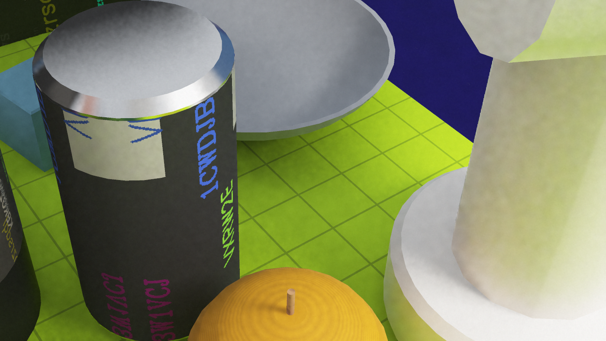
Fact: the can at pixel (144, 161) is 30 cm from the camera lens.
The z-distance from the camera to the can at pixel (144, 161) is 30 cm.
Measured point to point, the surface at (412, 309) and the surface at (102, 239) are 14 cm apart.
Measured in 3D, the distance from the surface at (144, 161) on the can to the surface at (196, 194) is 3 cm.
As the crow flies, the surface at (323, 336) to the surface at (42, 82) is 14 cm.
